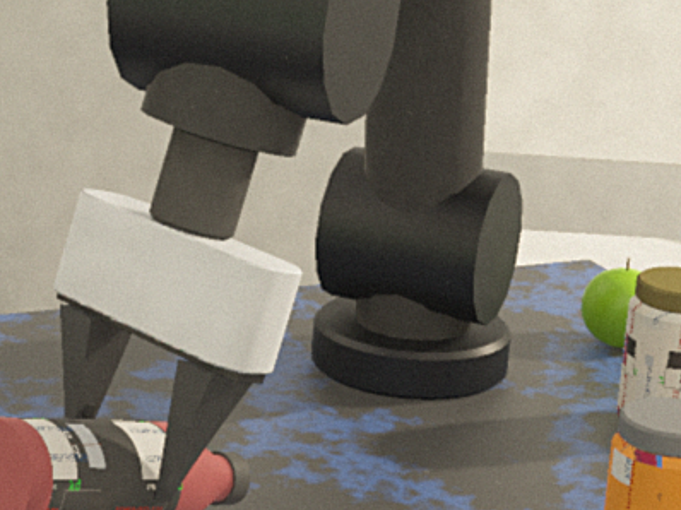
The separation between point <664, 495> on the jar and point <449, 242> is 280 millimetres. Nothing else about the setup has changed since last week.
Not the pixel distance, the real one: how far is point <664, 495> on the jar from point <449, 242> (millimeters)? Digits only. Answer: 280
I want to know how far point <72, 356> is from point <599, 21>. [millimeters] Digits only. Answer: 1517
